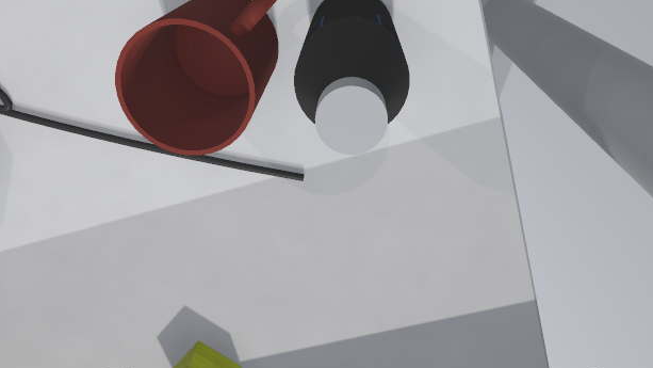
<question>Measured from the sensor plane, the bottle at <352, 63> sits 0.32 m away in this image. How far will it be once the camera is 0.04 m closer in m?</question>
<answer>0.28 m</answer>
